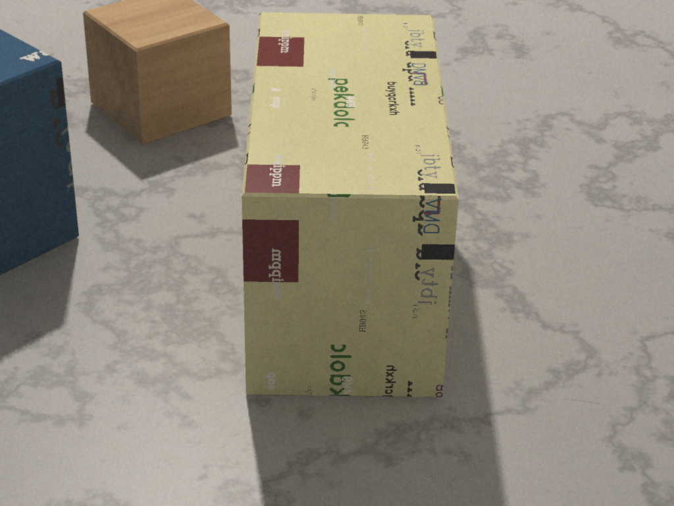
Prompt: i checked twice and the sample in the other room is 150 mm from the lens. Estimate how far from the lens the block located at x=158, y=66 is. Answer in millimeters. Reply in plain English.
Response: Measured from the camera, the block located at x=158, y=66 is 536 mm away.

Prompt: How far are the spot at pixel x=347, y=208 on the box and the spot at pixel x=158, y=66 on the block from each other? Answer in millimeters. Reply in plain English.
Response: As the crow flies, the spot at pixel x=347, y=208 on the box to the spot at pixel x=158, y=66 on the block is 174 mm.

